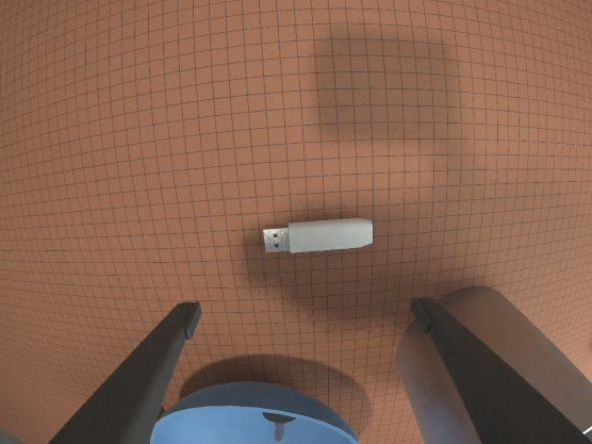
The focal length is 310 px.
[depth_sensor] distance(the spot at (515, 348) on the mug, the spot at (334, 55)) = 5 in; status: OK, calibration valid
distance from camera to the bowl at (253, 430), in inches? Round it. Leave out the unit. 6
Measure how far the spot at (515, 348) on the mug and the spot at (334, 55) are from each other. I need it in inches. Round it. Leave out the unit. 5
